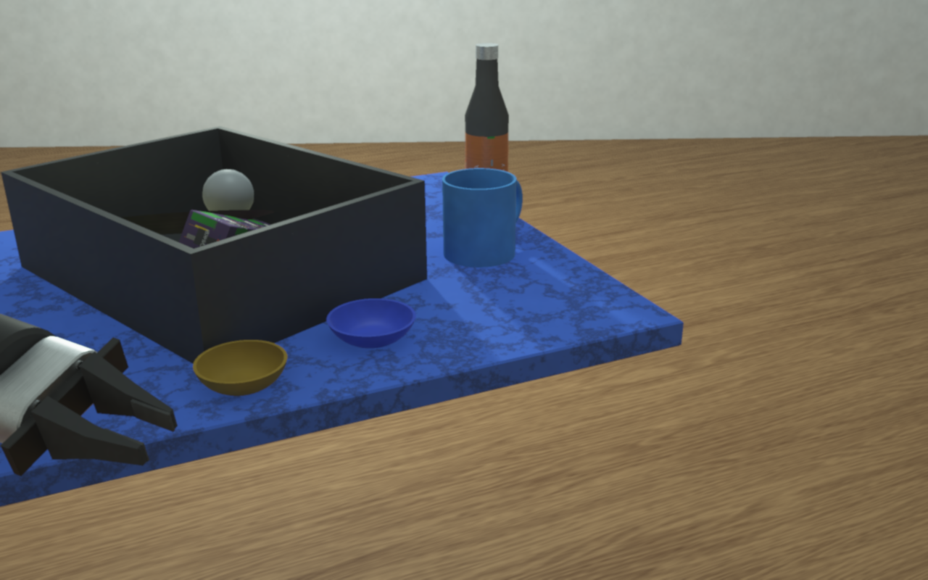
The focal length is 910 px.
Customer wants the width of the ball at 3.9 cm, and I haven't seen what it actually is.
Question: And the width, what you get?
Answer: 5.4 cm

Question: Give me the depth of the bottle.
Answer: 120.8 cm

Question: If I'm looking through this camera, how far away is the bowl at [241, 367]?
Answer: 85.8 cm

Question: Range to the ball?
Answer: 100.8 cm

